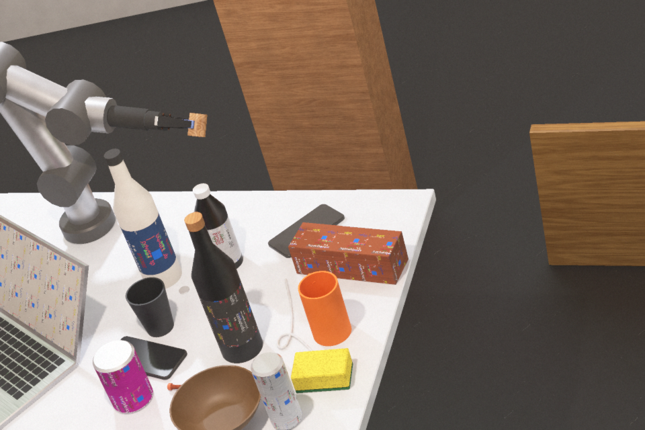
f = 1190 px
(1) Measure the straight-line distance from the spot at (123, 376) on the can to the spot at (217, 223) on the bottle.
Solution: 0.36 meters
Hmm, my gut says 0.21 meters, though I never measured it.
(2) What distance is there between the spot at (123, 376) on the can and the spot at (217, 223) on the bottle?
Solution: 0.36 meters
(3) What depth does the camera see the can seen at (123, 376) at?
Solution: 1.99 meters
